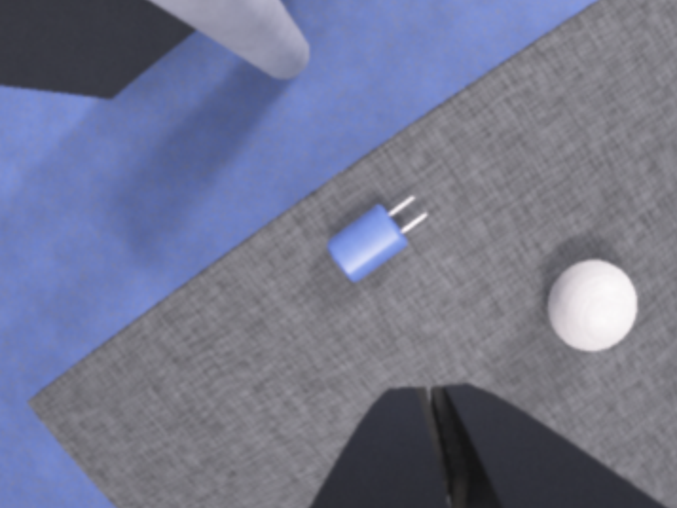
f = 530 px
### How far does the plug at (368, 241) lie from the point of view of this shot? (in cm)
~30.9 cm.

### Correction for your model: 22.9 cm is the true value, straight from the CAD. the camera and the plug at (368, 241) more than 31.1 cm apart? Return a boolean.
False

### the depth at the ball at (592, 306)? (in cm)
~20.9 cm.

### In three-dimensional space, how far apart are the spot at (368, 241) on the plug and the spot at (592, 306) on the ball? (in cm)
~10.1 cm.

